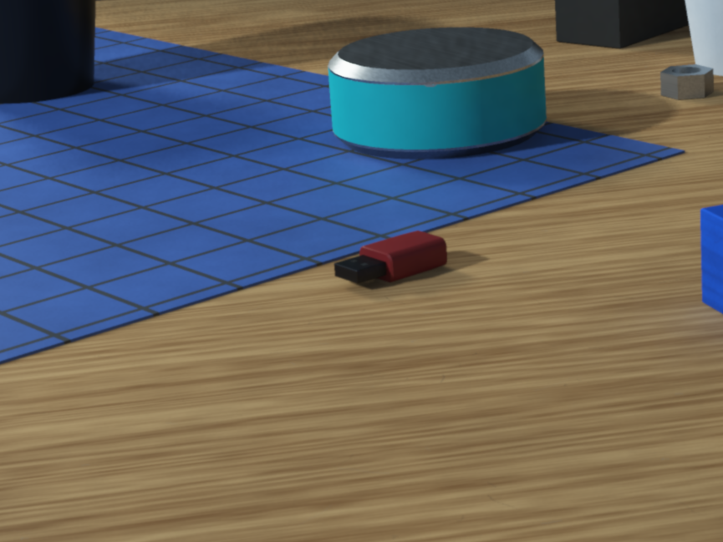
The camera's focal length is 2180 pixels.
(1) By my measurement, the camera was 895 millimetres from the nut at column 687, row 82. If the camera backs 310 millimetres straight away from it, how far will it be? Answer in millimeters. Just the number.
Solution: 1205
